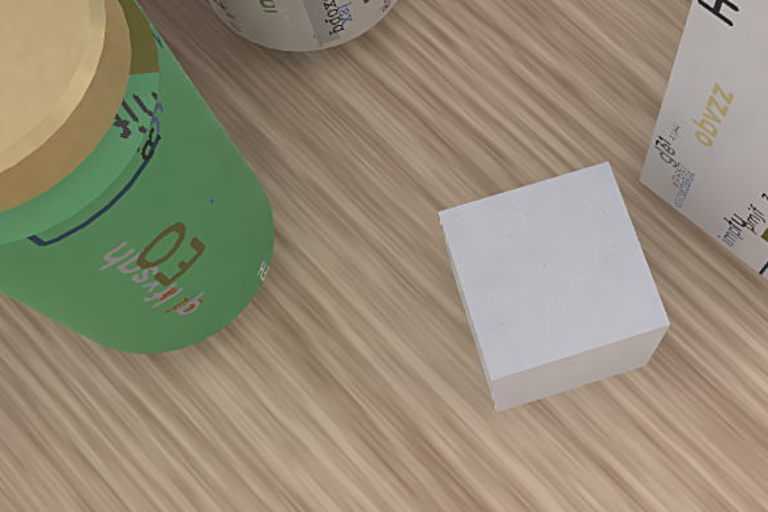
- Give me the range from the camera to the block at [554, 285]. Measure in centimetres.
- 21.8 cm
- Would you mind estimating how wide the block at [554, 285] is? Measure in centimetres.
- 4.6 cm
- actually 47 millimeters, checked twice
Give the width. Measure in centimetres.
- 4.7 cm
